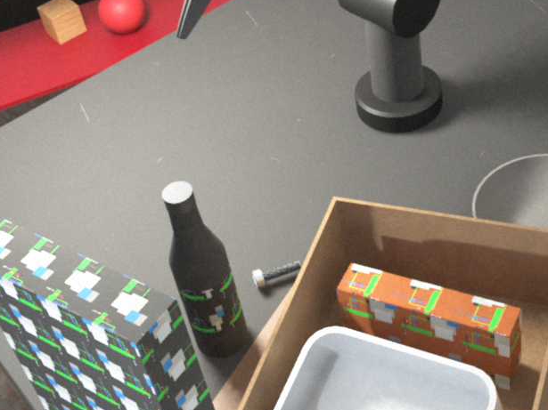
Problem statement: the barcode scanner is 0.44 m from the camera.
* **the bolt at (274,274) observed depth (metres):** 1.222
